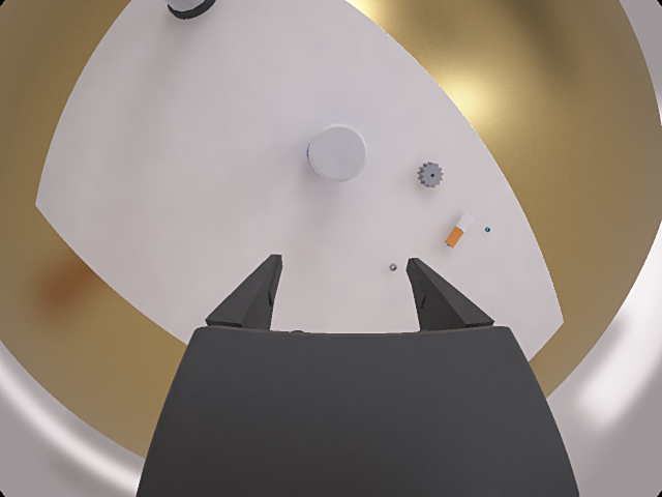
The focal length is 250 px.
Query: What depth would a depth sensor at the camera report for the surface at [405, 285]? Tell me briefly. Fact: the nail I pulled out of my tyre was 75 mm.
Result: Approximately 478 mm.
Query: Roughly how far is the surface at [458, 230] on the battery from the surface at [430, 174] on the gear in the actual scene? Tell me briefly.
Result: About 120 mm, straight-line.
